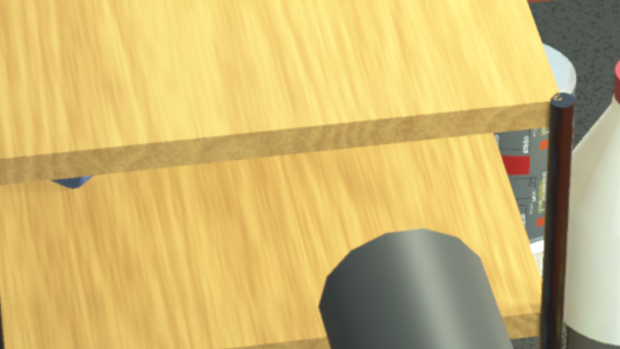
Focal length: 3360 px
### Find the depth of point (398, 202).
1.74 meters

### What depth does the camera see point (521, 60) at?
1.62 meters

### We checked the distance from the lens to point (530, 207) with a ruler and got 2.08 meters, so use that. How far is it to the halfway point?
1.04 meters

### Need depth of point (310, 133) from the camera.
1.58 meters

